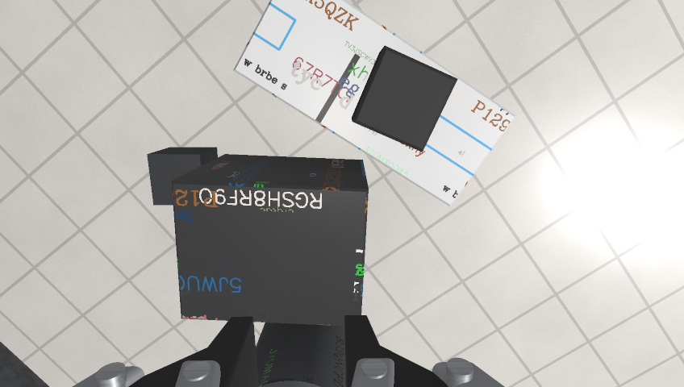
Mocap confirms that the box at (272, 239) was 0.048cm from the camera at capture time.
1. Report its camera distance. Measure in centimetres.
0.048cm can't be right. It looks like about 12.9cm.
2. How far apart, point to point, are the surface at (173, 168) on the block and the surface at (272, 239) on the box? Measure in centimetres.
6.1cm
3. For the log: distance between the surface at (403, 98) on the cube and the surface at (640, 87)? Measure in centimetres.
12cm
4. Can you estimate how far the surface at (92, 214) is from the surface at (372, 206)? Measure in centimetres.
13.4cm
